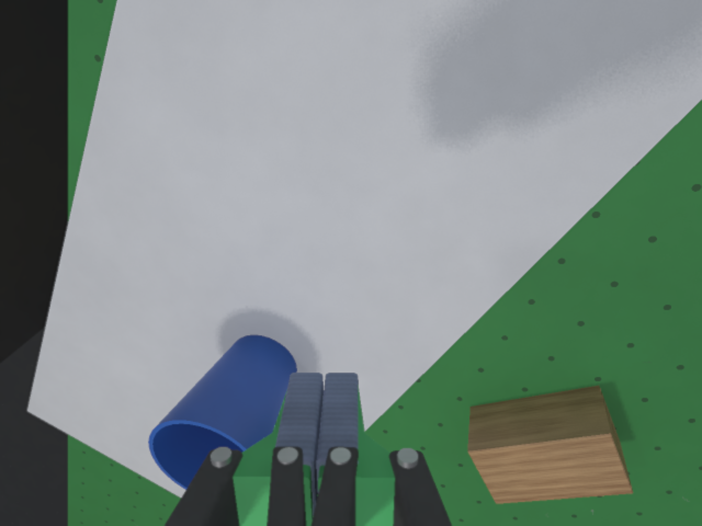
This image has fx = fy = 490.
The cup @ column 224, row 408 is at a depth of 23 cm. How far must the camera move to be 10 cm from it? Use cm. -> 13 cm
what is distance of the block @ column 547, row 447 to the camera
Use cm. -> 23 cm
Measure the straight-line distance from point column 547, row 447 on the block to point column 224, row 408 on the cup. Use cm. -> 15 cm
